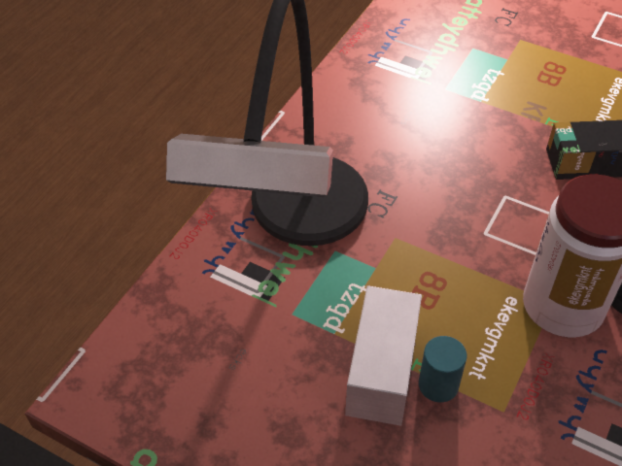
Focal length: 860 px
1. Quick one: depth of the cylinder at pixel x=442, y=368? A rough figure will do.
27 inches
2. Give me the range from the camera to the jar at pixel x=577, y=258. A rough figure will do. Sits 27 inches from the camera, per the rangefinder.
27 inches
